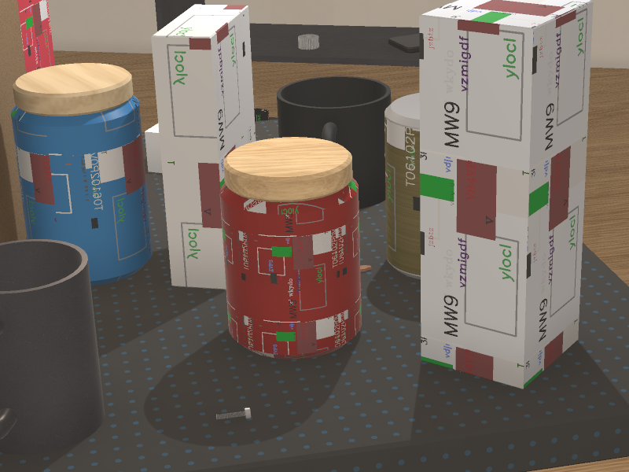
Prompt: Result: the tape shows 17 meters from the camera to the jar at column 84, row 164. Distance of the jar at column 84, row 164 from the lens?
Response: It looks closer to 0.851 meters, so I'd double-check that 17 meters.

